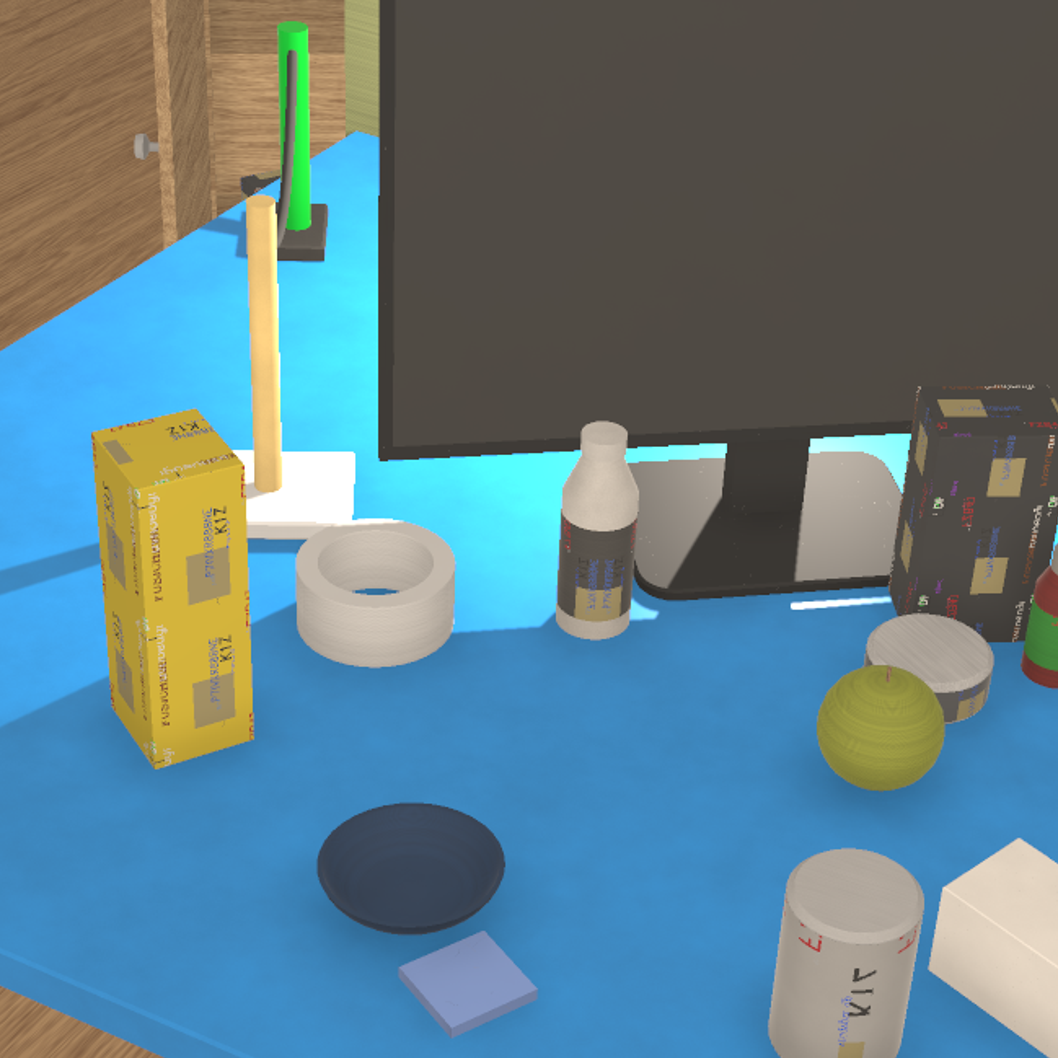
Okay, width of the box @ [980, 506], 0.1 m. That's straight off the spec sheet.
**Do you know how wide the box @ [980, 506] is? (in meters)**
0.1 m

